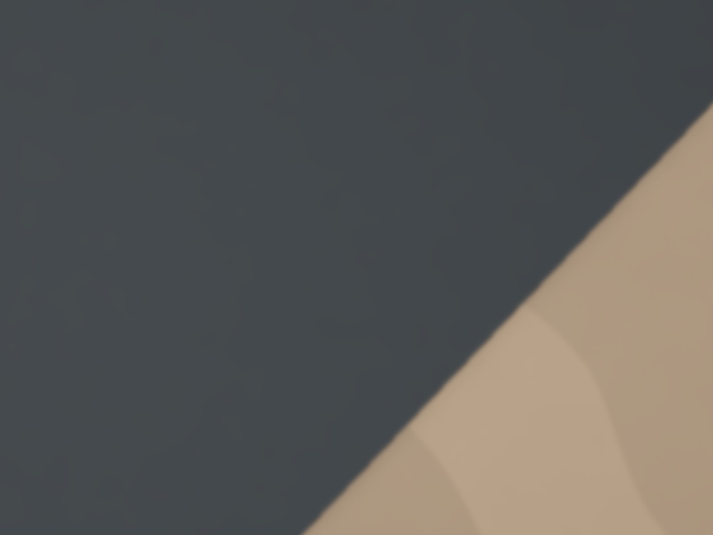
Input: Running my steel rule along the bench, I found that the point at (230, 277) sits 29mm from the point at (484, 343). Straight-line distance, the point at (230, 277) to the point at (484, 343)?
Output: 29mm.
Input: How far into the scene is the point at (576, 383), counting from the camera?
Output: Approximately 132mm.
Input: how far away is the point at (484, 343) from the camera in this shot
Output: Approximately 134mm.
